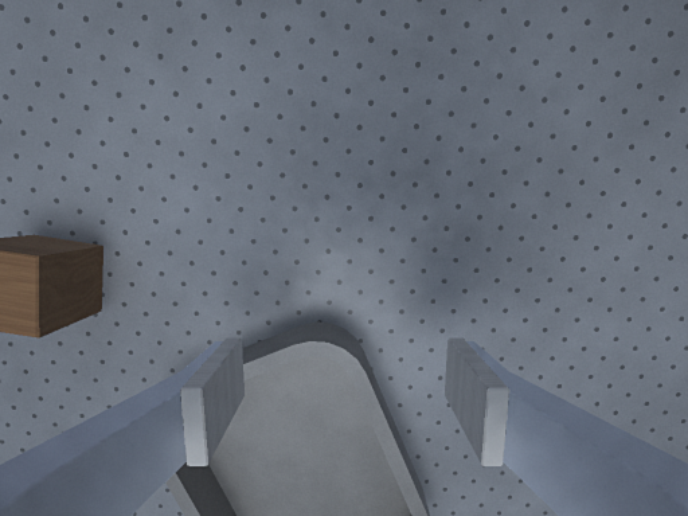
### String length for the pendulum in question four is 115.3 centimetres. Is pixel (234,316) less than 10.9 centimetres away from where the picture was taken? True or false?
False.

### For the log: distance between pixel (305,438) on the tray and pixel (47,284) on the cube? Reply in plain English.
The segment joining pixel (305,438) on the tray and pixel (47,284) on the cube has a length of 14.7 centimetres.

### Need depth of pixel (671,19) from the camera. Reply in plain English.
Seen from the camera, pixel (671,19) lies at a depth of 14.4 centimetres.

